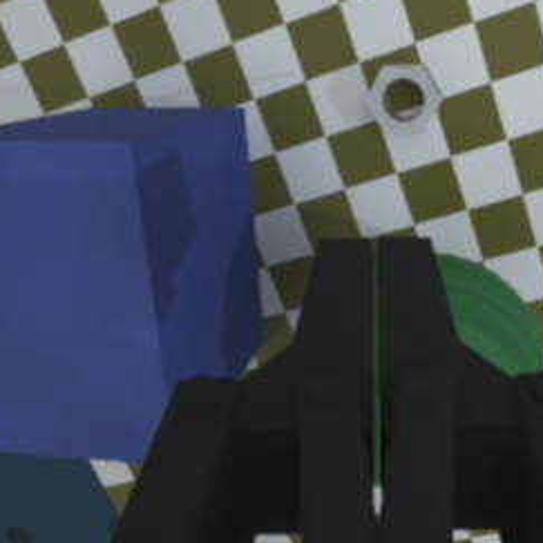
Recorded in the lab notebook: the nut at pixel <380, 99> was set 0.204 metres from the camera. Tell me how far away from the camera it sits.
Based on your figure, 0.204 metres.
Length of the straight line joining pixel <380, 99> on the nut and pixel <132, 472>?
Straight line: 0.225 metres.
